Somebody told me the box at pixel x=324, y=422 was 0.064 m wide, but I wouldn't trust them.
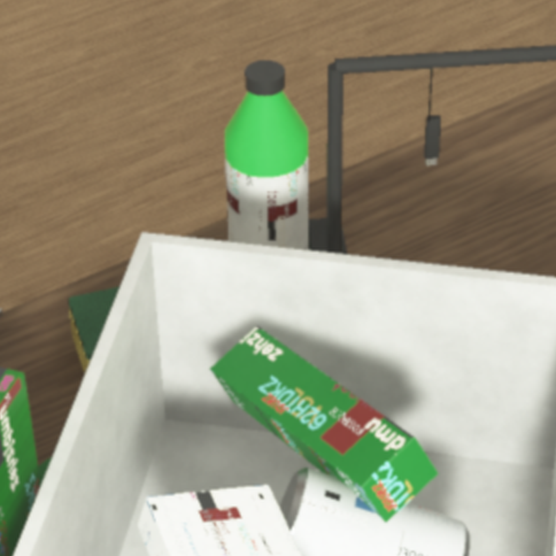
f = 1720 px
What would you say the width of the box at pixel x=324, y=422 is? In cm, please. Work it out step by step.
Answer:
Depth ≈ 105.6 cm
Endpoints: (299, 452), (348, 389)
Size in pixels = √((348 - 299)² + (452 - 389)²) = 80 px
Actual size = depth × size in pixels / focal length = 105.6 × 80 / 1720 = 4.9 cm
